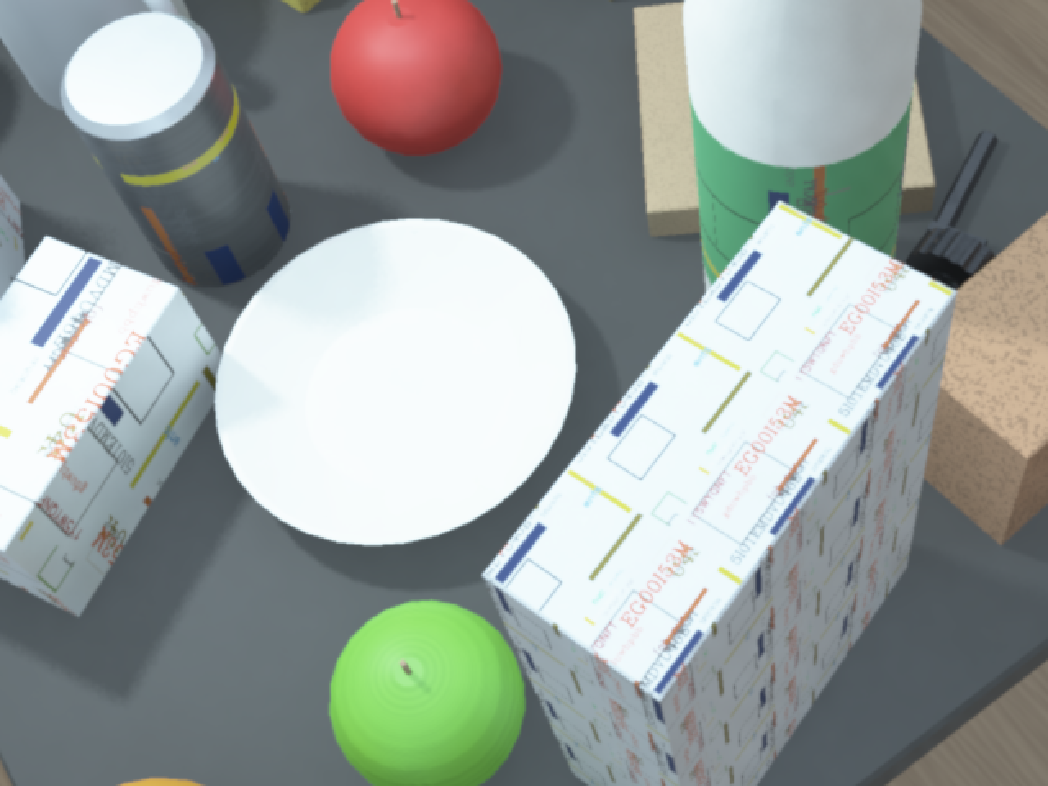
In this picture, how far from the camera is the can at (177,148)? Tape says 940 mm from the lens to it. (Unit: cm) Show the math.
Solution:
Depth = 94.0 cm (your figure)
No estimate is needed, so the answer is 94.0 cm.
